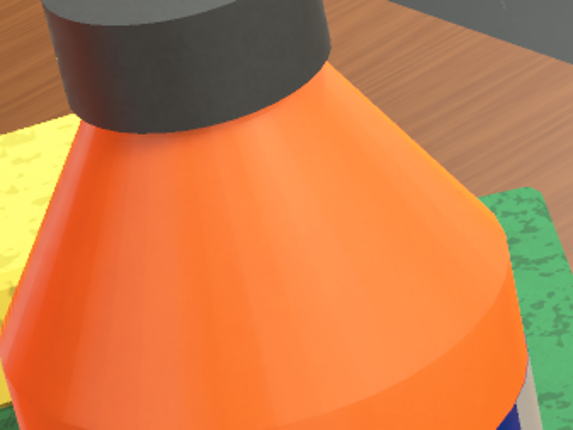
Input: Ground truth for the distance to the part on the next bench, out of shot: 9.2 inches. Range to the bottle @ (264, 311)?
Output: 12.2 inches
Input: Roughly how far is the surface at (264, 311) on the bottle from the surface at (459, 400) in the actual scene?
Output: 1 inch
